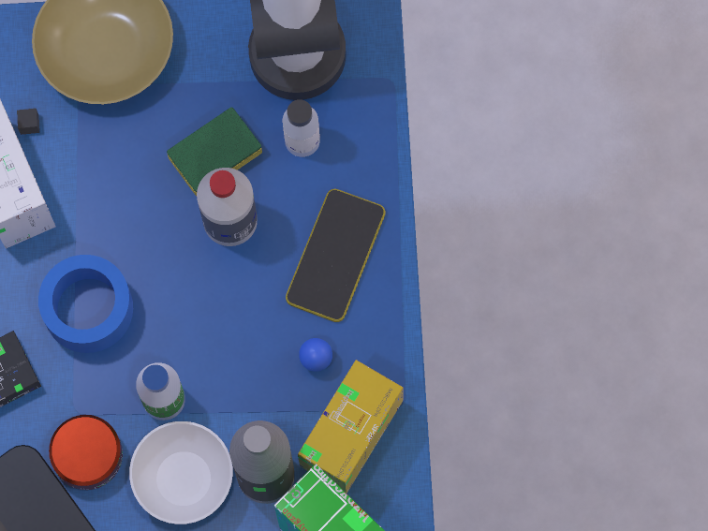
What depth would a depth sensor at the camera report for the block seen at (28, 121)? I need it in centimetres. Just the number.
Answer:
295
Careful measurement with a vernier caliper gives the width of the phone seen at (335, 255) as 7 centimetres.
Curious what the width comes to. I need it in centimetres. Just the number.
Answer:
7
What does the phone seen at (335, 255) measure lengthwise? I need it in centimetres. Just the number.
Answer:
14
